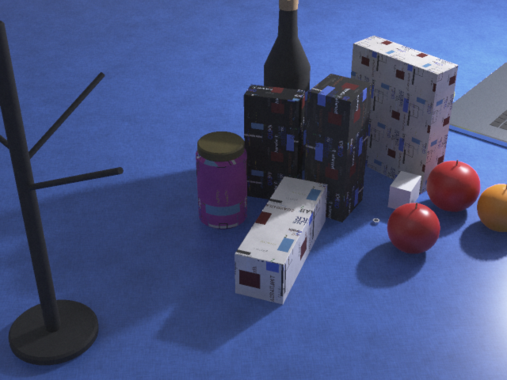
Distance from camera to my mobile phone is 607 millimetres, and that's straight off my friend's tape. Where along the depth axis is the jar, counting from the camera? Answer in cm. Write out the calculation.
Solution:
True span ≈ 14.9 cm
Endpoints: (221, 131), (221, 229)
Apparent span = 229 - 131 = 98 px
Focal length ≈ 770 px
Depth = focal length * true span / apparent span = 770 * 14.9 / 98 = 117.1 cm
